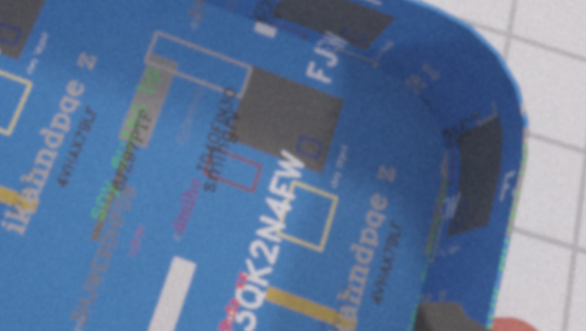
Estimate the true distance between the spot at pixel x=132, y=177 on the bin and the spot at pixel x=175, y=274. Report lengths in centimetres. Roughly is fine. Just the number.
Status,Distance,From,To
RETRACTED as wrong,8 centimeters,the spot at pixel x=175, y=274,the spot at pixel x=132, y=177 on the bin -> 5
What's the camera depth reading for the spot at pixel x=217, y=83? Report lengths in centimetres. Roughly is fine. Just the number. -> 37
